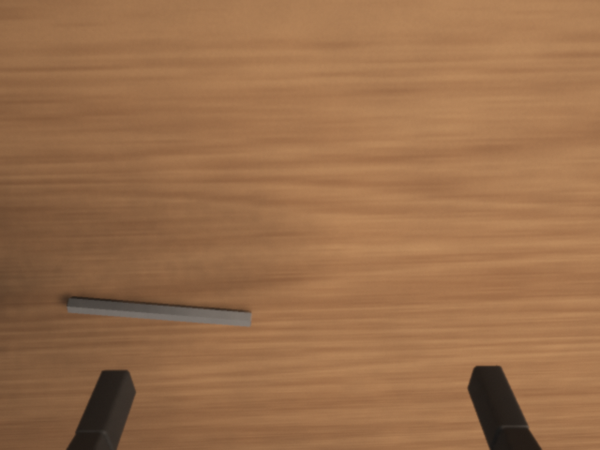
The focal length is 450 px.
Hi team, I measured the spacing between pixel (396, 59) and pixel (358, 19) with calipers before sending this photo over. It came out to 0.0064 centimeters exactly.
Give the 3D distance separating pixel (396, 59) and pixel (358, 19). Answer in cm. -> I think there's been a mix-up: it looks like 1.8 centimeters, not 0.0064 centimeters.
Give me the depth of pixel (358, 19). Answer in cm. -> approximately 14.3 centimeters
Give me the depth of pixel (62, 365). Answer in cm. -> approximately 23.4 centimeters
